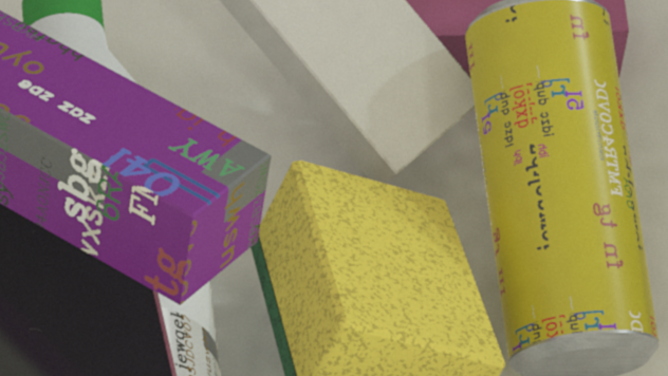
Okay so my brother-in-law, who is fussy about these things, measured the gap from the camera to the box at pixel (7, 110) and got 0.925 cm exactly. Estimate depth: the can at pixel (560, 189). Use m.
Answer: About 1.028 m from the camera.
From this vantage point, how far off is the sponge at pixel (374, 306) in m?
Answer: It's about 0.981 m away.
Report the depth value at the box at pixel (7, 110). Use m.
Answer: It looks closer to 0.925 m, so I'd double-check that 0.925 cm.
